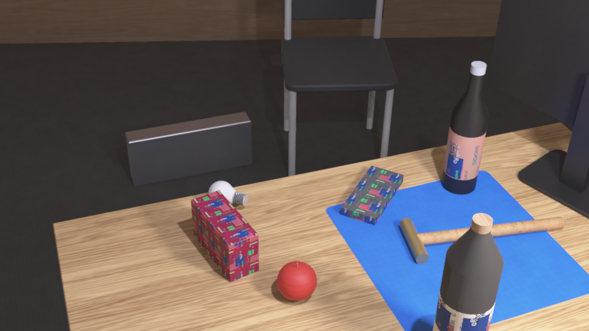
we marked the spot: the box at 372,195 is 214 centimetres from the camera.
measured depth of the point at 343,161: 434 centimetres
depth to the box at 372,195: 214 centimetres
